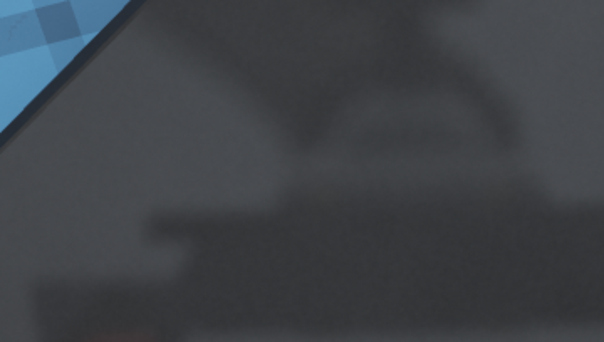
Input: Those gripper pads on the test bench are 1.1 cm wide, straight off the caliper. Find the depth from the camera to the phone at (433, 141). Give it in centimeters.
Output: 9.8 cm
